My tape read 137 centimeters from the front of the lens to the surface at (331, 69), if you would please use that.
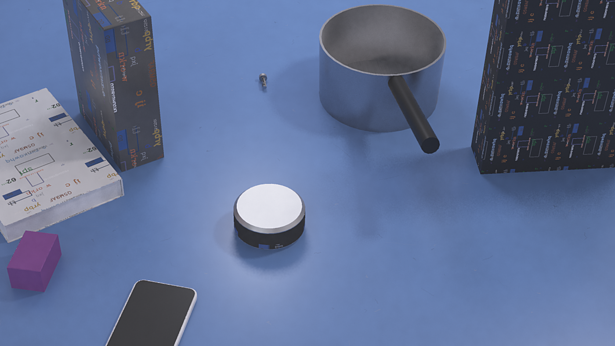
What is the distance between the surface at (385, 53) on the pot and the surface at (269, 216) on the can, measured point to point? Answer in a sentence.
It comes to 40 centimeters.
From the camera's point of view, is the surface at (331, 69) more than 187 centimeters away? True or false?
false
